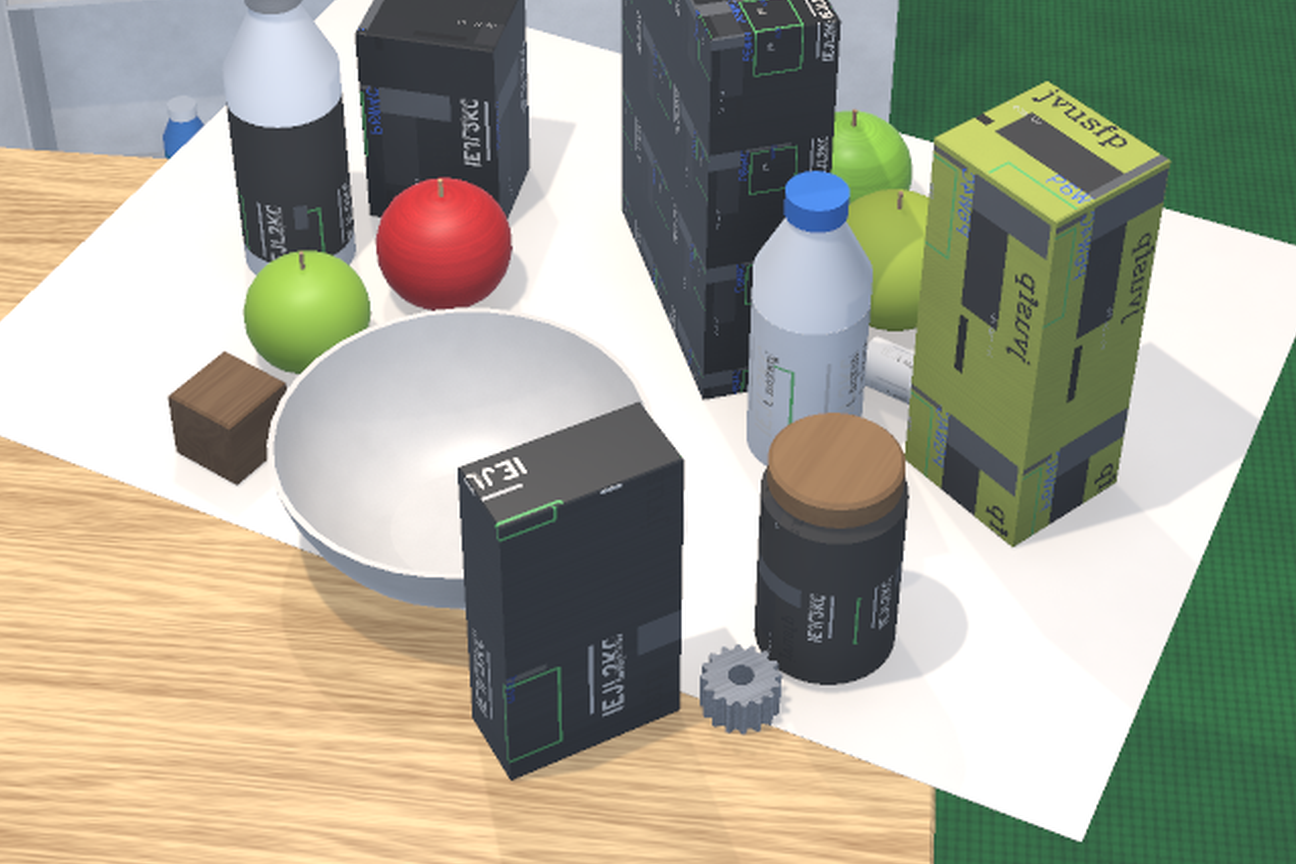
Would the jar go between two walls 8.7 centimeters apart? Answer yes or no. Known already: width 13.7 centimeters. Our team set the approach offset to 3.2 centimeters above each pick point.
No
